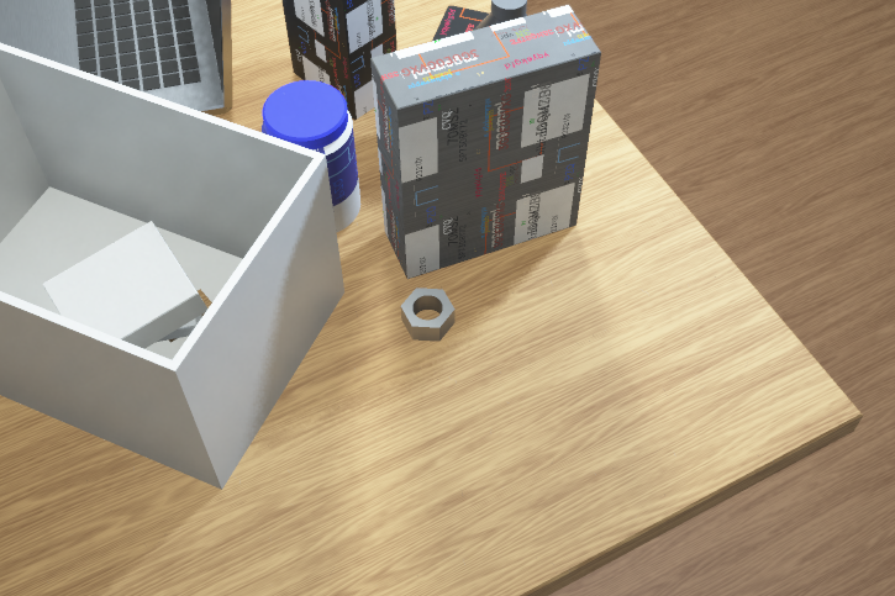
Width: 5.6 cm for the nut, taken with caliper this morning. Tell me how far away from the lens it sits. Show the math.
Real size ≈ 5.6 cm (as stated)
Edge pixels: (401, 314), (453, 314)
Apparent size = 453 - 401 = 52 px
Focal length ≈ 1110 px
Distance = focal length * real size / apparent size = 1110 * 5.6 / 52 = 119.5 cm
